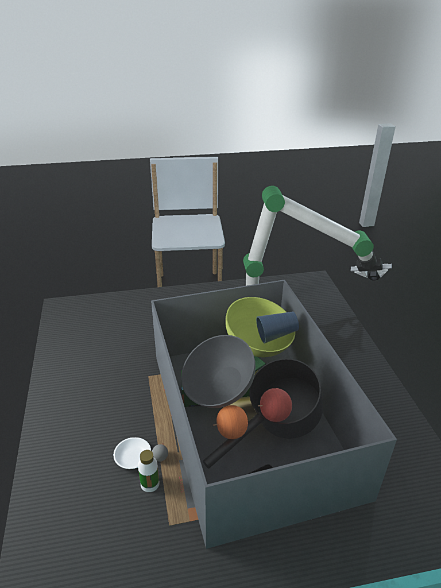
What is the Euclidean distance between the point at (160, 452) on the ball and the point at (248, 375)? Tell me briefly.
Close to 283 millimeters.
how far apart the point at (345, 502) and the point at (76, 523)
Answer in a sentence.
My estimate is 590 millimeters.
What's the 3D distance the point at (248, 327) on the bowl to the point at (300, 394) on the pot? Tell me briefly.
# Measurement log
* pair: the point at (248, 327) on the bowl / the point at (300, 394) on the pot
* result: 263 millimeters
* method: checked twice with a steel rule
263 millimeters
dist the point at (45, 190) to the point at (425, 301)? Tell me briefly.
Straight line: 3497 millimeters.
